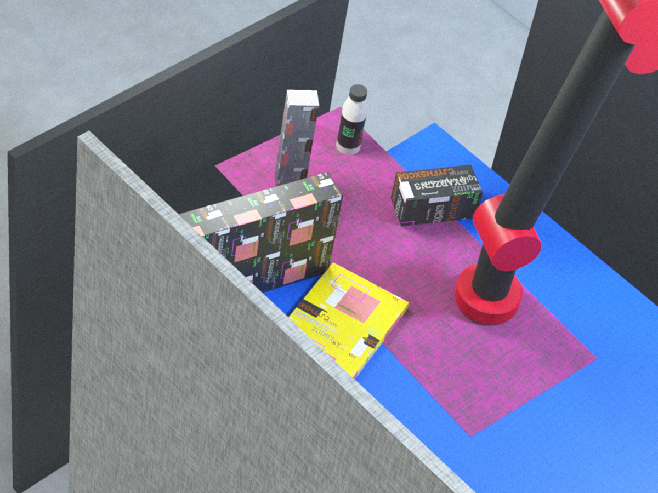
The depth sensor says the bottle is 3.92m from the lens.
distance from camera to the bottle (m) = 3.92
